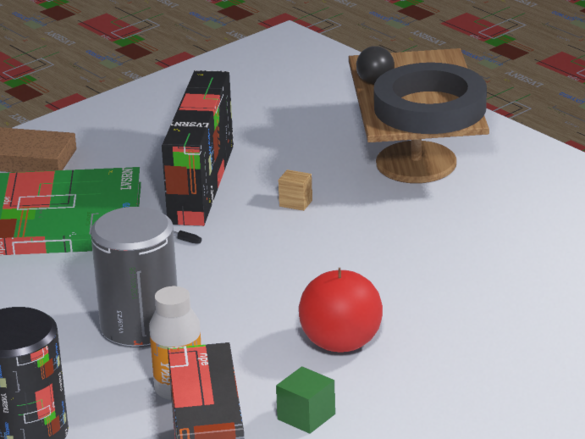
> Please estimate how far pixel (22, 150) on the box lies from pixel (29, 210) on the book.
Approx. 0.13 metres
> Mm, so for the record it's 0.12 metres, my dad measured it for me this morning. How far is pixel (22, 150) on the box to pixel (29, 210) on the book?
0.12 metres
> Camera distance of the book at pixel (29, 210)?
Approx. 1.89 metres
